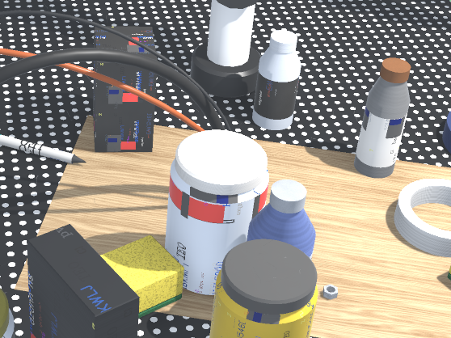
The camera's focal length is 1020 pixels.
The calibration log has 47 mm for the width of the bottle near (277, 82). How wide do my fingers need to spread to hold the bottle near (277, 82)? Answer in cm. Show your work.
Actual span = 4.7 cm (as stated)
No estimate is needed, so the answer is 4.7 cm.
